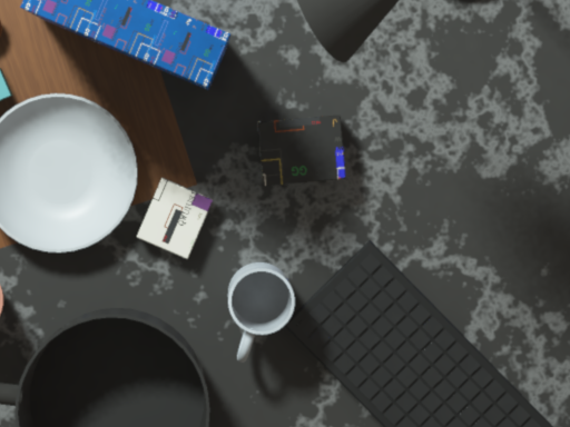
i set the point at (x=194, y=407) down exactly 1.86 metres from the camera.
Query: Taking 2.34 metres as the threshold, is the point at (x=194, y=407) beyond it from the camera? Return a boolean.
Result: False
